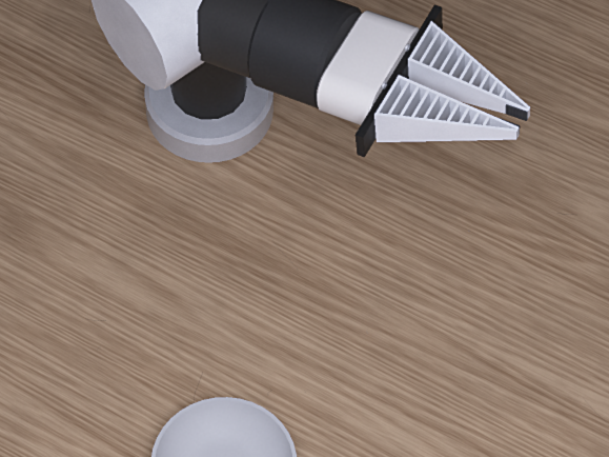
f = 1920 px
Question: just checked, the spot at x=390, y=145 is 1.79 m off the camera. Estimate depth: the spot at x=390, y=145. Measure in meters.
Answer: 1.79

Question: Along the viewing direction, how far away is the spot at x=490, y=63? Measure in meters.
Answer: 1.84

